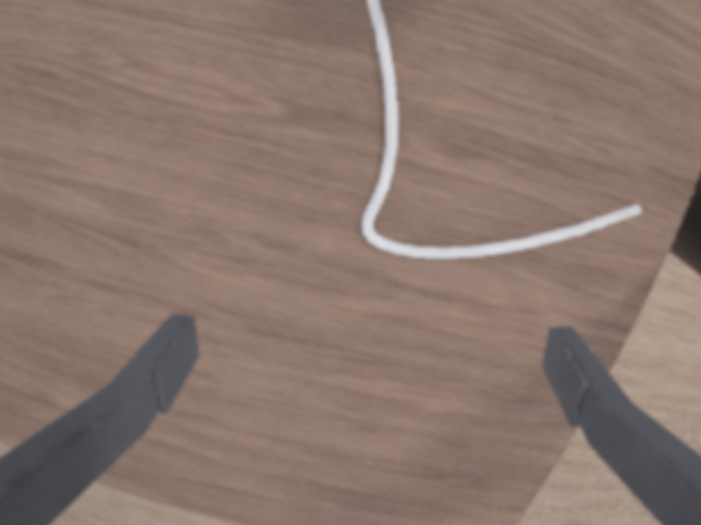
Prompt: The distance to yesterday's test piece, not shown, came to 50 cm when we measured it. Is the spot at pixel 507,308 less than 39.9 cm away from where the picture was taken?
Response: yep

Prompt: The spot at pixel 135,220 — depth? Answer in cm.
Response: 32.2

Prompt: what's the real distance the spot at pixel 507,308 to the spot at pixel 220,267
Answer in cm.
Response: 18.6

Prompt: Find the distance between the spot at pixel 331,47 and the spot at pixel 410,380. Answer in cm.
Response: 22.2

